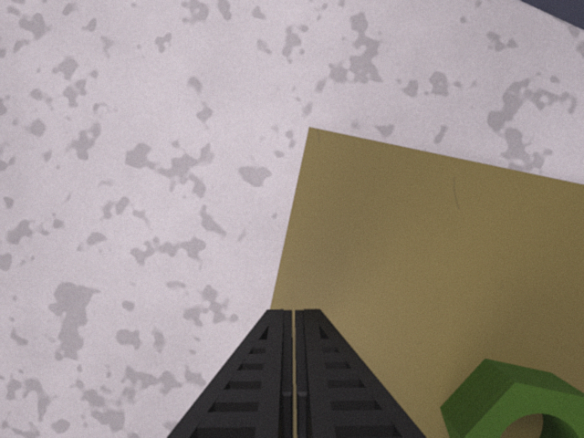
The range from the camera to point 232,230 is 120 millimeters.
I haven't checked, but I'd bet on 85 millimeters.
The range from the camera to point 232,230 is 120 millimeters.
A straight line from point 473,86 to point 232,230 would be 78 millimeters long.
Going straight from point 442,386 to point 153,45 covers 125 millimeters.
